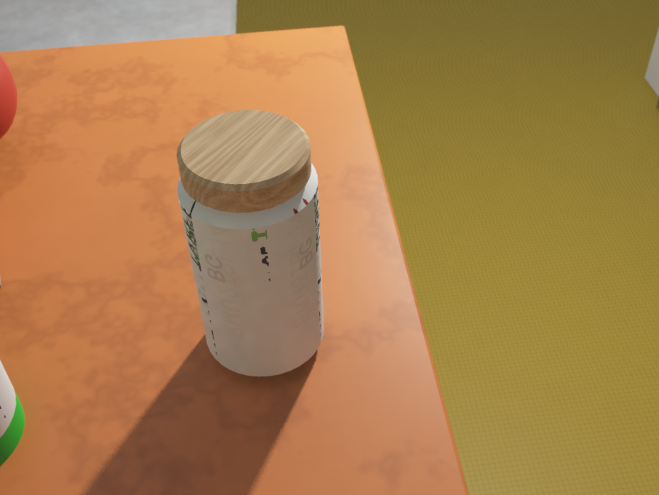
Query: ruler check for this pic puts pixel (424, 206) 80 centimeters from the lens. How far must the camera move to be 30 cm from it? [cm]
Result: 50 cm
